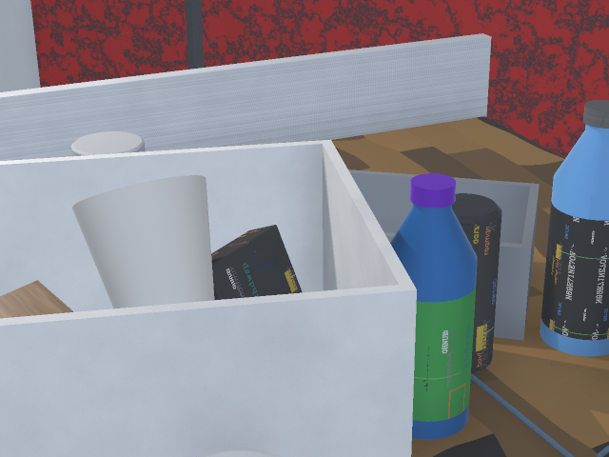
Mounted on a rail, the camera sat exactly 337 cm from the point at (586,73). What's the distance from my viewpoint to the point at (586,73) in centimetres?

The point at (586,73) is at a depth of 337 cm.

